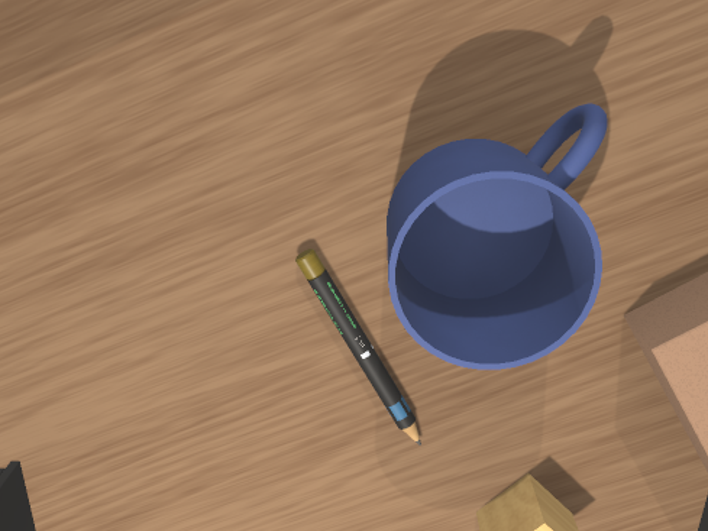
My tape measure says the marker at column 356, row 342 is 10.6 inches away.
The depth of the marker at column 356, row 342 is 10.6 inches.
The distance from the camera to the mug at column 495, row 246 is 10.2 inches.
